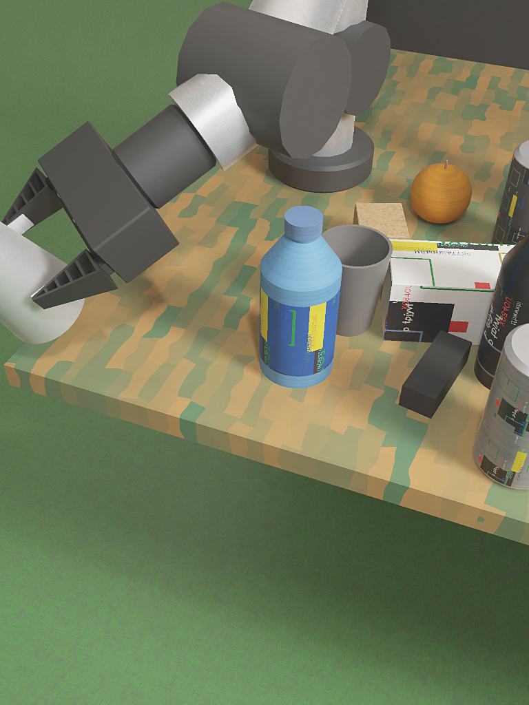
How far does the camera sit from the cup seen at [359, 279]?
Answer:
About 26.6 inches.
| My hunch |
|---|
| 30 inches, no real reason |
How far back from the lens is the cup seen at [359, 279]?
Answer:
Estimated at 26.6 inches.
